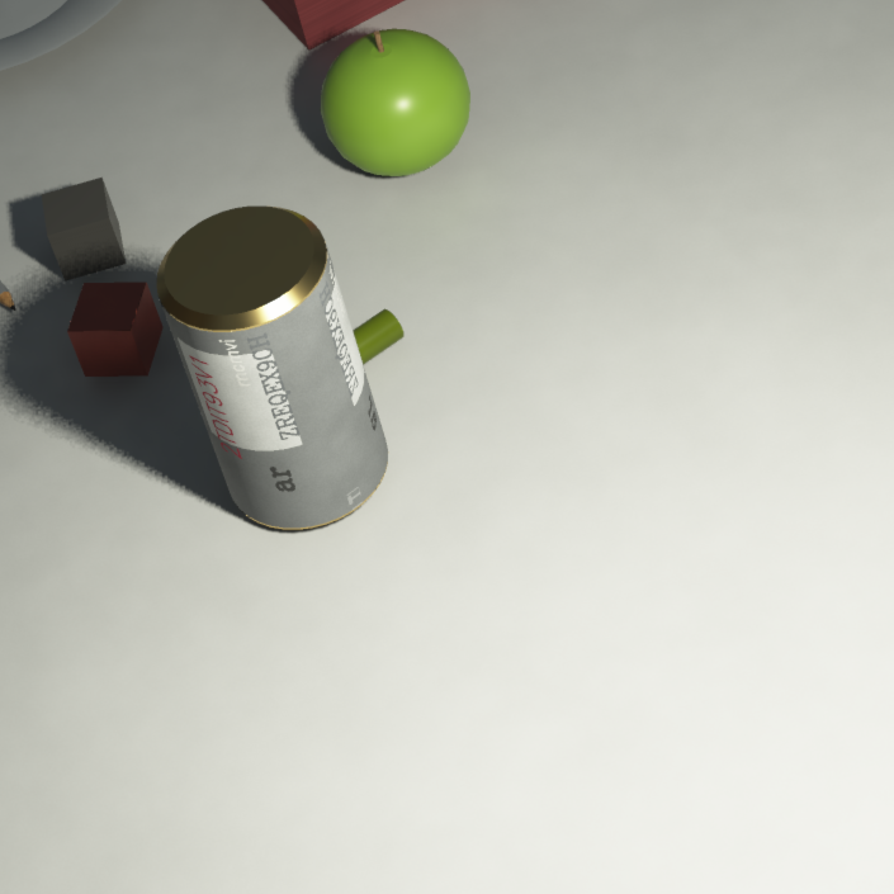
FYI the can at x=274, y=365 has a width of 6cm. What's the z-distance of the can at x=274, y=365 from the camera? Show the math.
Real size ≈ 6.0 cm (as stated)
Opposite edges: (196, 396), (354, 338)
Apparent size = √((354 − 196)² + (396 − 338)²) = 168 px
Focal length ≈ 2940 px
Depth = focal length × real size / apparent size = 2940 × 6.0 / 168 = 105.0 cm
